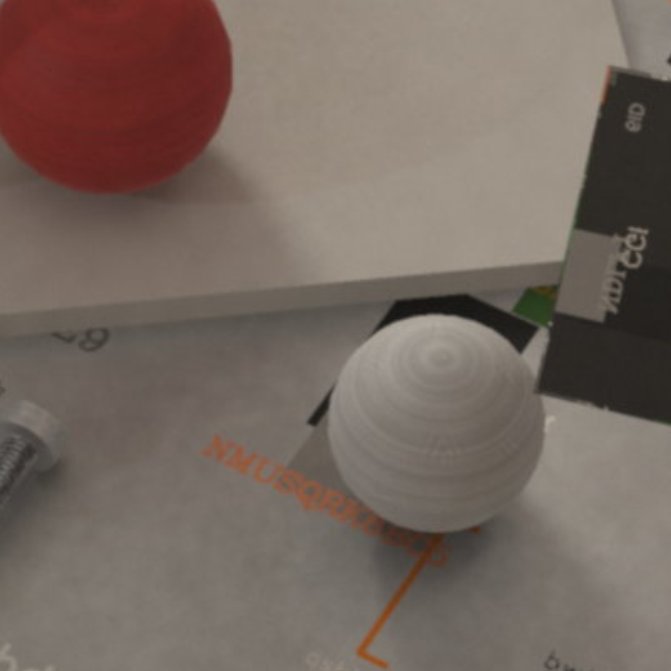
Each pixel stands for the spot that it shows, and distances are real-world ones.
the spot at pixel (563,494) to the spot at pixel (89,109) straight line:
19.3 centimeters
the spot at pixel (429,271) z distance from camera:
108.5 centimeters
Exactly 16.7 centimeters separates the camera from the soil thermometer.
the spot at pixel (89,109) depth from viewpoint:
104.8 centimeters
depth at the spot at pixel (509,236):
109.5 centimeters
